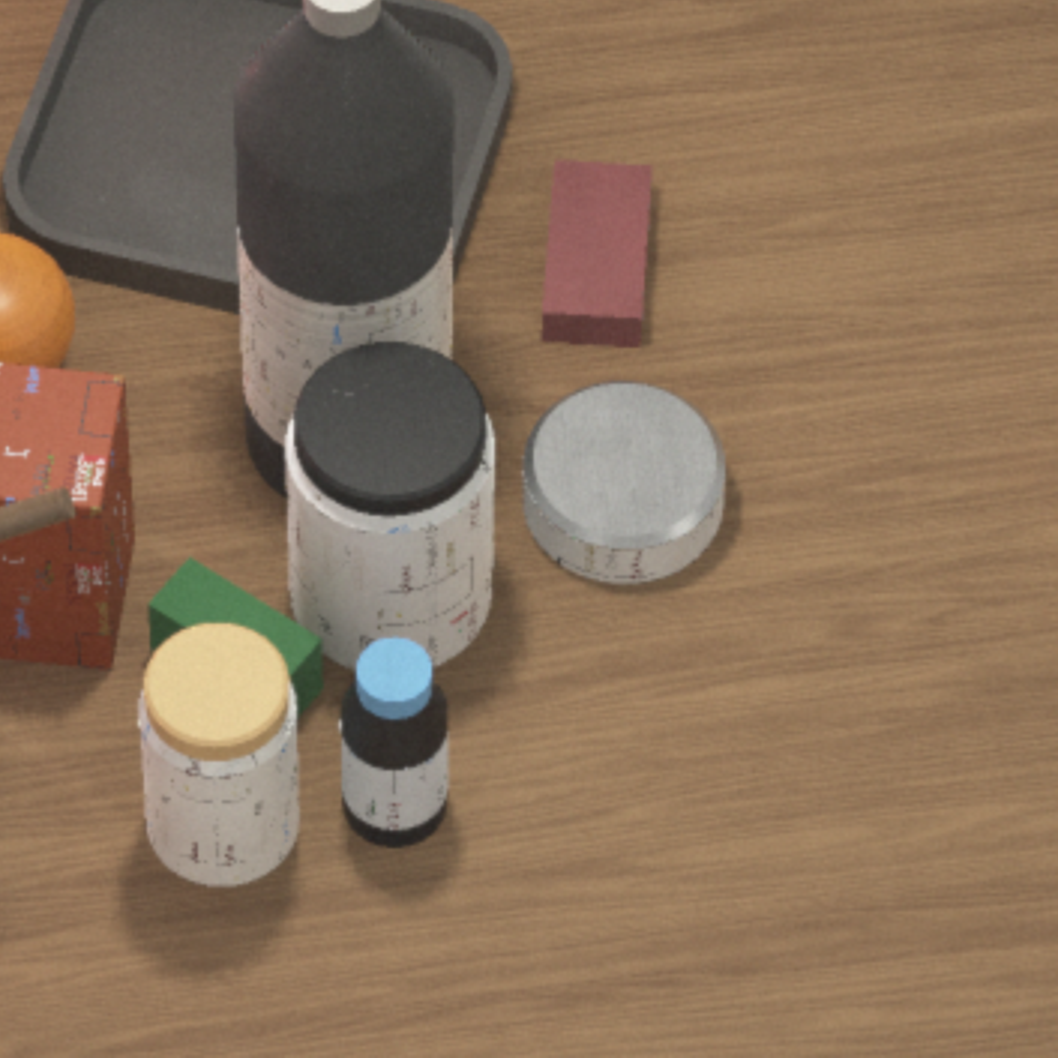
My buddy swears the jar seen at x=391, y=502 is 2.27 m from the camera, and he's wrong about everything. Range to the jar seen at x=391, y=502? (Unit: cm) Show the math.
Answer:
Real span ≈ 12.4 cm
Endpoints: (389, 343), (389, 636)
Span in pixels = 636 − 343 = 293 px
Focal length ≈ 6320 px
Distance = focal length × real span / span in pixels = 6320 × 12.4 / 293 = 267.5 cm
